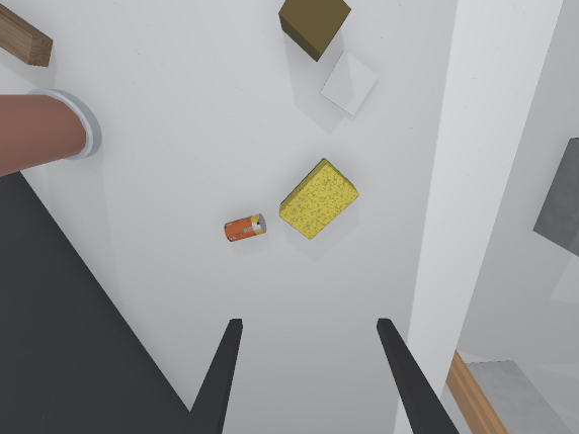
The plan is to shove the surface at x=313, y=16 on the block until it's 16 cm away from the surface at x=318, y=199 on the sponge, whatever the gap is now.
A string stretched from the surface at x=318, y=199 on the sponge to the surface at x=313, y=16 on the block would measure 19.8 cm.
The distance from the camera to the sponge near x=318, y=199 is 33.5 cm.
